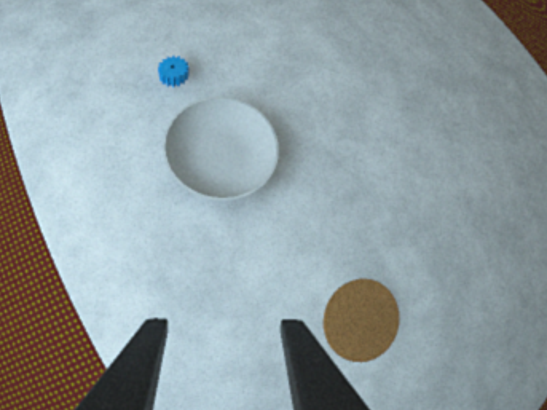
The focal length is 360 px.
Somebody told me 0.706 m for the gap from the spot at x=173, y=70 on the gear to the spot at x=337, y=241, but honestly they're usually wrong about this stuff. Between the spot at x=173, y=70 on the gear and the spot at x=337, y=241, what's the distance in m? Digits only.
0.289
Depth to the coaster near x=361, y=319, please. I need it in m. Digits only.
0.38
